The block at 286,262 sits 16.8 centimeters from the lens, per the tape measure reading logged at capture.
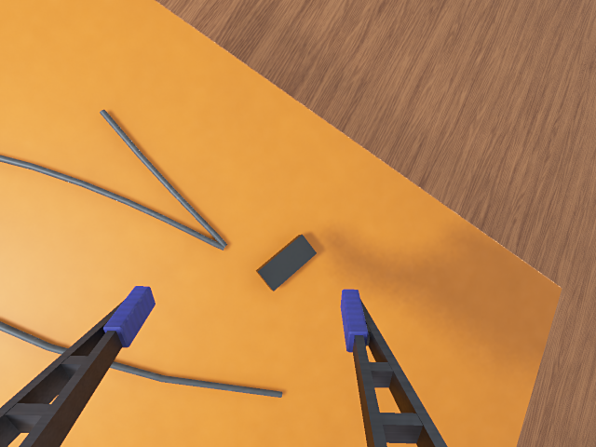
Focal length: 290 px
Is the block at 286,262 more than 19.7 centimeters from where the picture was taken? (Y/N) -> N
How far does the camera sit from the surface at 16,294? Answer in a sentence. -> That's 13.6 centimeters.
